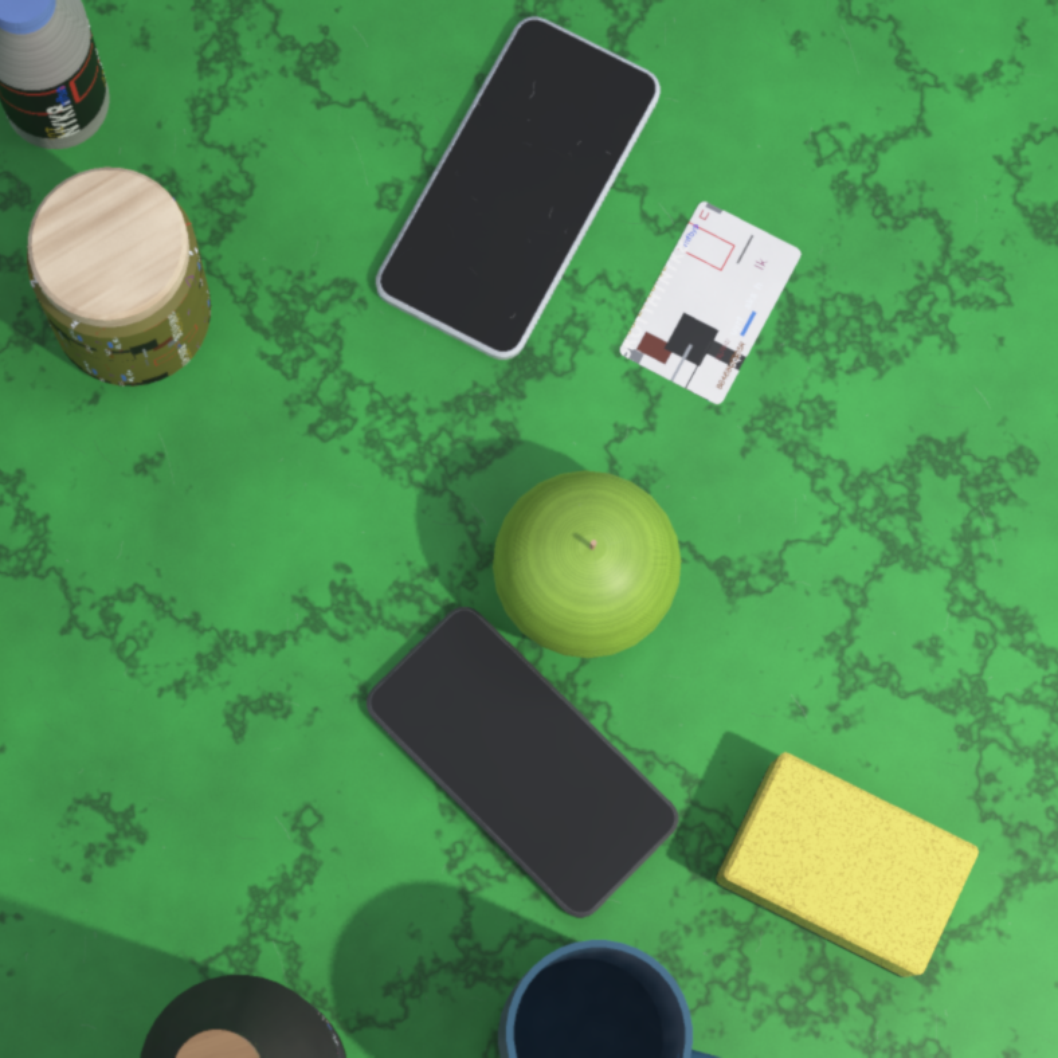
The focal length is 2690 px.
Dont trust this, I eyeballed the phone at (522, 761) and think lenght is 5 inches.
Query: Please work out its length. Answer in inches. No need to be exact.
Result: 6 inches.
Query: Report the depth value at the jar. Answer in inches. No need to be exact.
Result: 46 inches.
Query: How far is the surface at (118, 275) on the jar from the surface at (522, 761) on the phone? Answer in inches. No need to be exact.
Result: 11 inches.
